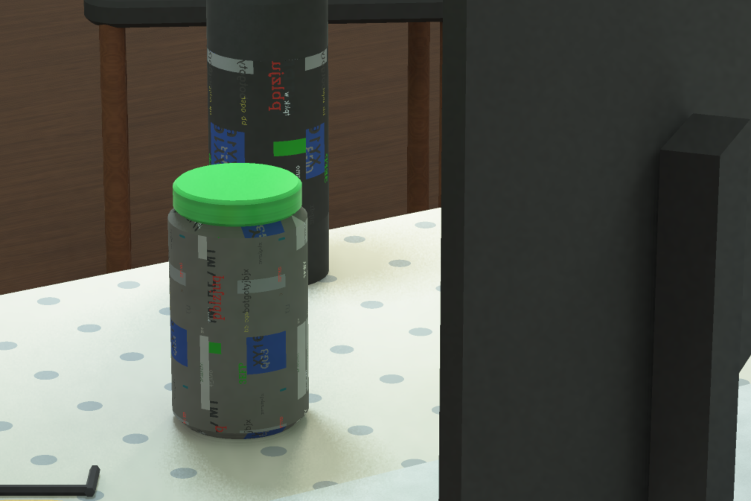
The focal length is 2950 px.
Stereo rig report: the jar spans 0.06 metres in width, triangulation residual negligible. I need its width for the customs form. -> 0.06 metres.
